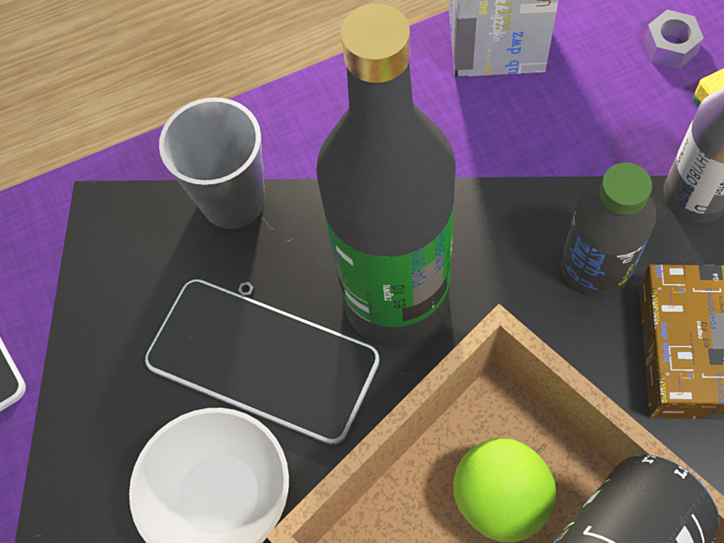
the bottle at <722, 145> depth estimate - 61 cm.
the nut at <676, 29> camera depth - 76.3 cm.
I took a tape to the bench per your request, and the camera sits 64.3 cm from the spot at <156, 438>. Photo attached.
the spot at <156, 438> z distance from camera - 64.3 cm.
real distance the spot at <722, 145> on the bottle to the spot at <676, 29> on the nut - 19.7 cm.
